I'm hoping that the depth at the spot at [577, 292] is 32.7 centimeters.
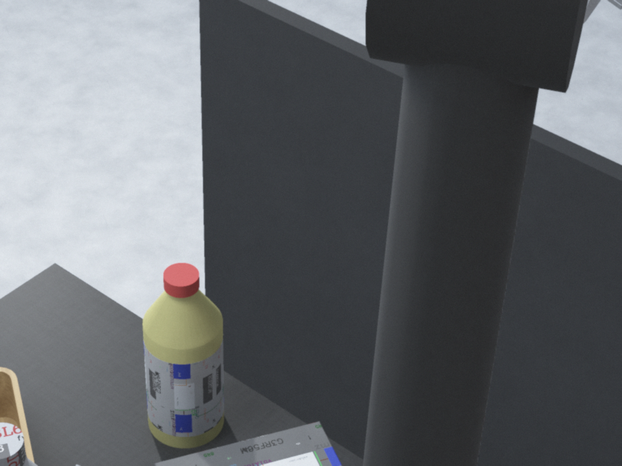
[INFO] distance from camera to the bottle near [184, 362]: 123.7 centimeters
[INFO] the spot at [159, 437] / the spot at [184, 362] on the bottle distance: 10.7 centimeters
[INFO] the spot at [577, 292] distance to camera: 135.9 centimeters
